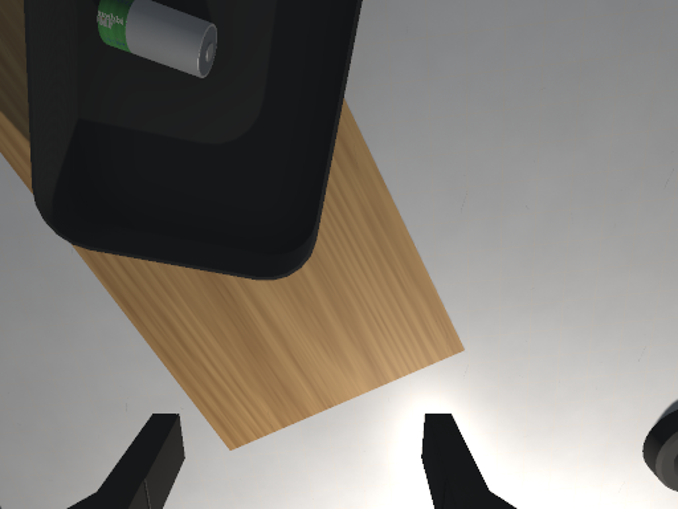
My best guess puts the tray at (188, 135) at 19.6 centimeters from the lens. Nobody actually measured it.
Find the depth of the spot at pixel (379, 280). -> Around 34.1 centimeters.
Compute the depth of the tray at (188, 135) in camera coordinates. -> It's about 29.9 centimeters away.
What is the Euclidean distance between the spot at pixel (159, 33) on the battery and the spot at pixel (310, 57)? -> Roughly 9.4 centimeters.
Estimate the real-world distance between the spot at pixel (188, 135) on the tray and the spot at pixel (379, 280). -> About 18.1 centimeters.
